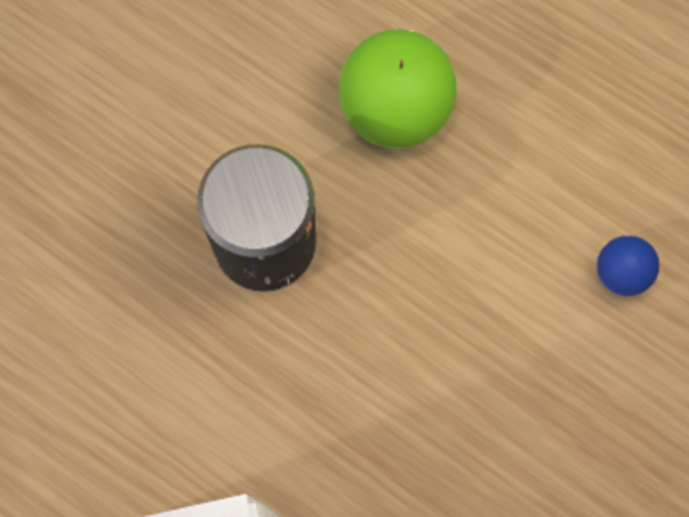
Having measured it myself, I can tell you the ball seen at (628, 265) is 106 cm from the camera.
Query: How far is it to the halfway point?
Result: 53 cm.
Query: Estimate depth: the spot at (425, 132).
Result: Roughly 107.8 cm.
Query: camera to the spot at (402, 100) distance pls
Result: Roughly 105.2 cm.
